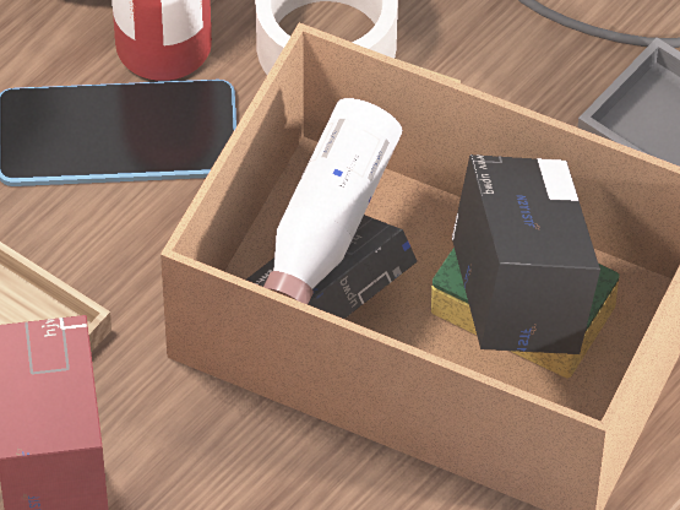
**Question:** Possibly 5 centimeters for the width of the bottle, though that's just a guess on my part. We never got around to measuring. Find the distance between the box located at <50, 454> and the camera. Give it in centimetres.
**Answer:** Relative to the camera, the box located at <50, 454> sits at a depth of 213 centimeters.

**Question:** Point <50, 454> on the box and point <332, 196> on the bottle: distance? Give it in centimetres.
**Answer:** The straight-line distance between point <50, 454> on the box and point <332, 196> on the bottle is 29 centimeters.

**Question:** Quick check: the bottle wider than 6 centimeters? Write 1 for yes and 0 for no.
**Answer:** 0

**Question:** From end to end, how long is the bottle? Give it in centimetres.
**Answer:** Along its longest axis, the bottle measures 14 centimeters.

